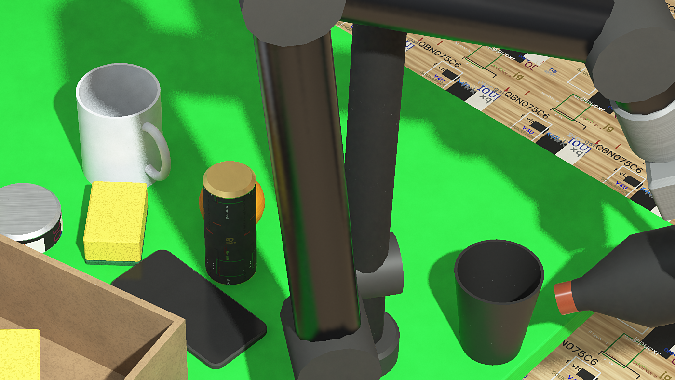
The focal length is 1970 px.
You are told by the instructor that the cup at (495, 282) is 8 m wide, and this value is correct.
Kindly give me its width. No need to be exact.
8 m can't be right. It looks like about 8 cm.
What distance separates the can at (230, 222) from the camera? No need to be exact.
196 cm
